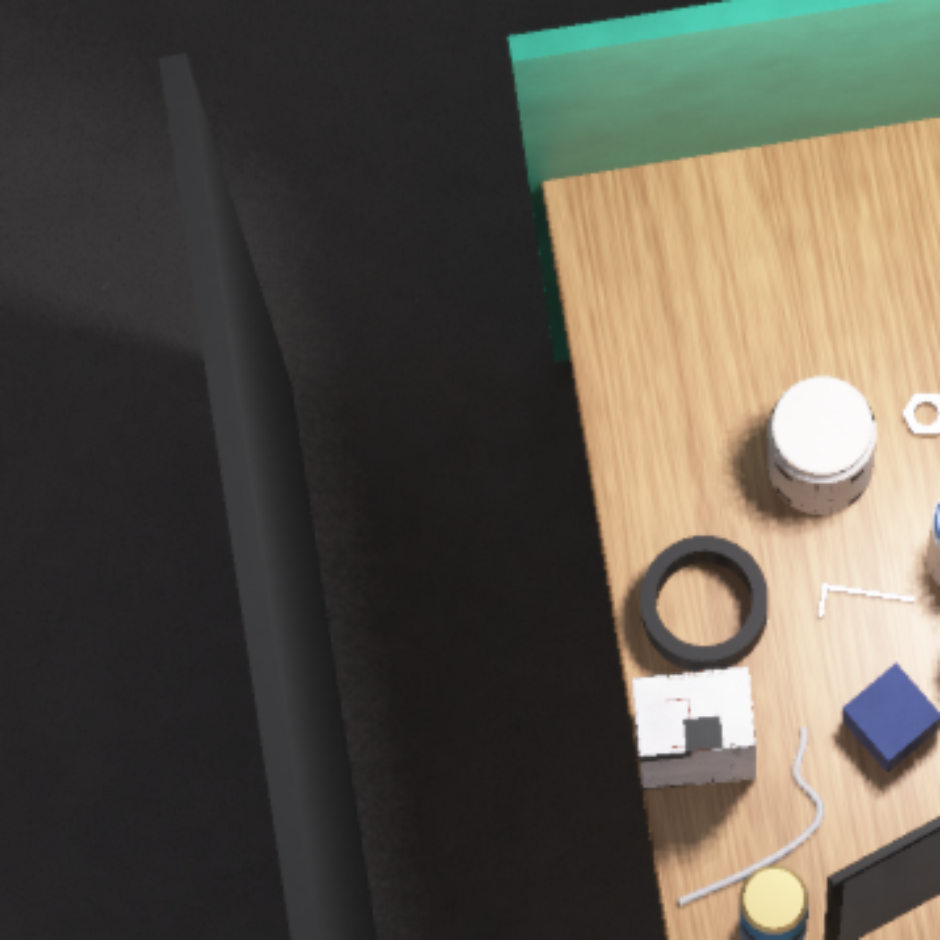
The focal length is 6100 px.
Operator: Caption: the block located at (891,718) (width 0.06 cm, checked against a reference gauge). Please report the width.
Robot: That 0.06 cm doesn't fit this picture. I'd estimate 0.06 meters.
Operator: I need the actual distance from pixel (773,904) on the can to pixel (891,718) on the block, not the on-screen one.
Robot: Approximately 0.2 meters
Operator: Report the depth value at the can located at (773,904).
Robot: Approximately 4.63 meters
